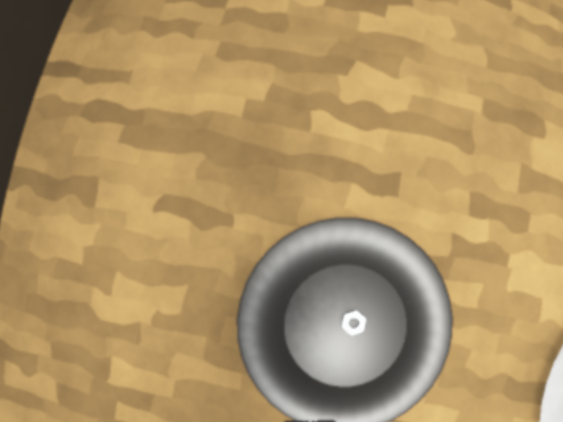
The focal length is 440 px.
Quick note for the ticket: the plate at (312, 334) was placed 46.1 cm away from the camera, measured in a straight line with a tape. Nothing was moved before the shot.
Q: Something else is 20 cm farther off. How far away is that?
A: 66.1 cm.
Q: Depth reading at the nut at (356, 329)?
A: Approximately 44.8 cm.
